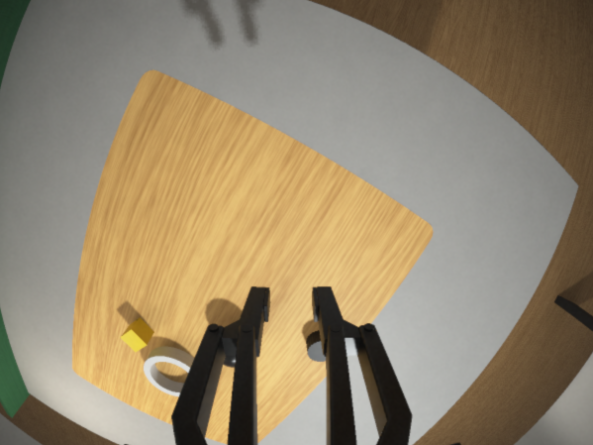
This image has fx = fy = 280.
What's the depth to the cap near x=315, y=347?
Roughly 35.7 cm.
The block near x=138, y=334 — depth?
33.4 cm or so.
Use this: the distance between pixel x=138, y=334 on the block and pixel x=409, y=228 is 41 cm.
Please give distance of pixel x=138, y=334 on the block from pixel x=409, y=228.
41 cm
